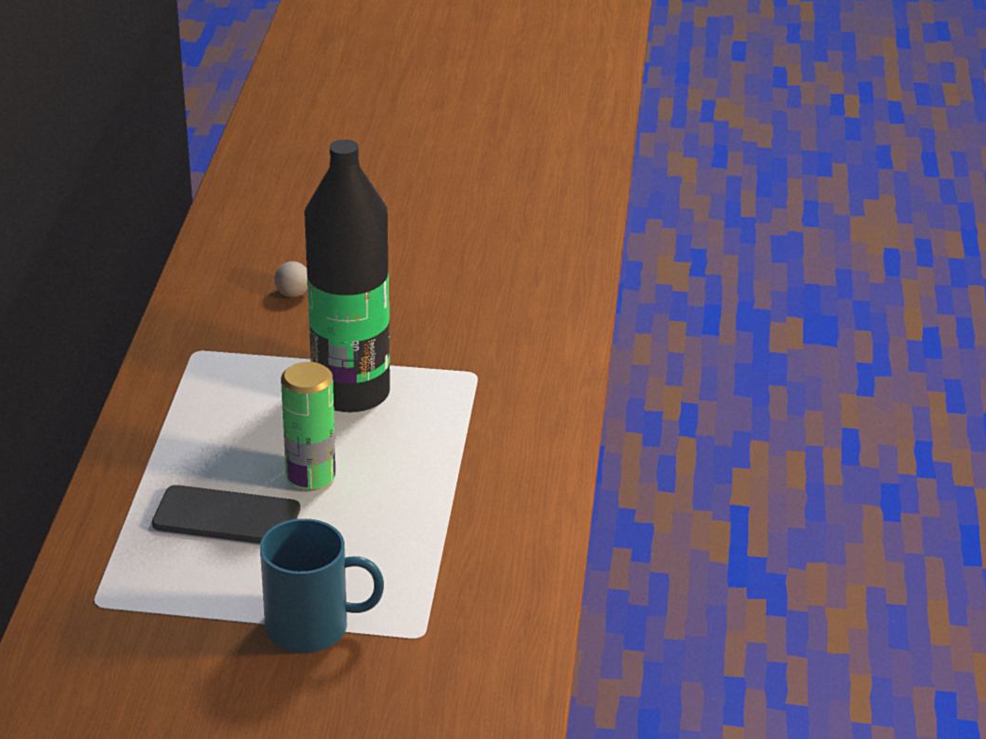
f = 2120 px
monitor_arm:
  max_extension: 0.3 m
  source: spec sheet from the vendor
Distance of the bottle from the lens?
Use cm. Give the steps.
Physical span ≈ 8.6 cm
Opposite edges: (307, 276), (388, 274)
Span in the image = √((388 − 307)² + (276 − 274)²) = 81 px
Distance = focal length × physical span ÷ span in the image = 2120 × 8.6 ÷ 81 = 225.1 cm
